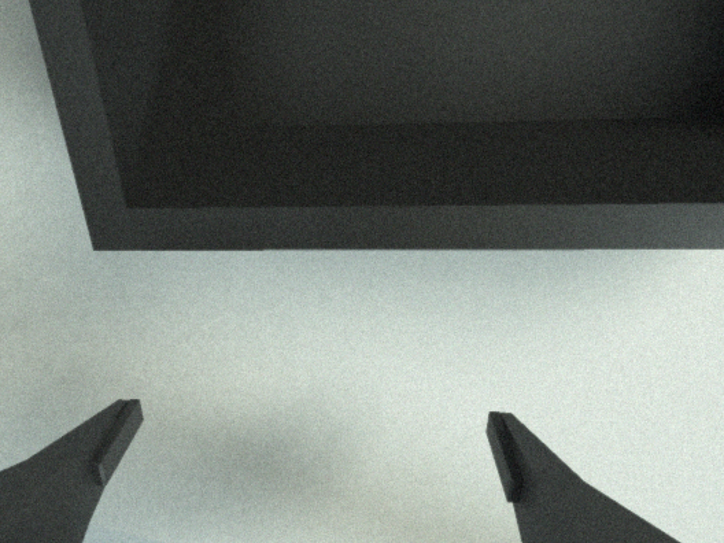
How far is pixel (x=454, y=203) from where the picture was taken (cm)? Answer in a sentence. Pixel (x=454, y=203) sits 7.5 cm from the camera.
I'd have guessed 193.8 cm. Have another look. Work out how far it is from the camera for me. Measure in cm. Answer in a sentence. The camera depth at pixel (x=454, y=203) is 7.5 cm.
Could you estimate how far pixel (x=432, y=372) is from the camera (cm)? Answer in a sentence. The camera is separated from pixel (x=432, y=372) by 17.5 cm.
